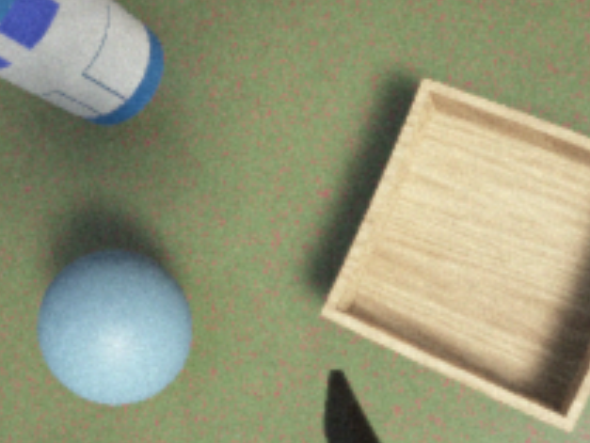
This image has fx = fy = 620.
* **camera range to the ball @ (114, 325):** 22 cm
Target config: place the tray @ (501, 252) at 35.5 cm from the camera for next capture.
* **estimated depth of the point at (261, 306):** 26.9 cm
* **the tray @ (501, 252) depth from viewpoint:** 23.7 cm
